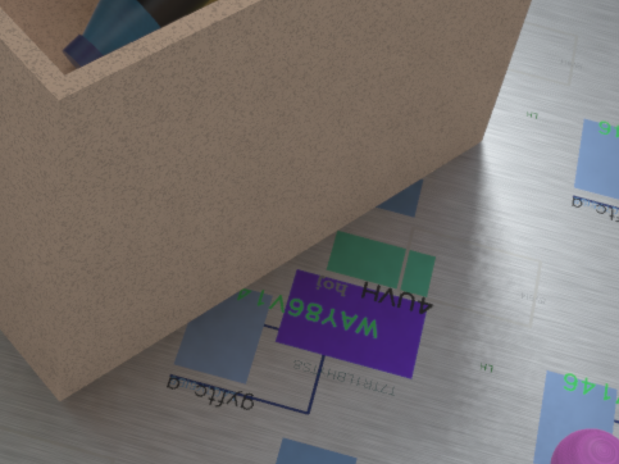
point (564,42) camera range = 90.4cm
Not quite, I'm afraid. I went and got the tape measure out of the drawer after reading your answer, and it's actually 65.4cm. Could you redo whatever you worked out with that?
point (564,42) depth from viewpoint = 65.4cm
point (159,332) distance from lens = 52.3cm
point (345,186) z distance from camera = 54.6cm
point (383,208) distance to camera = 58cm
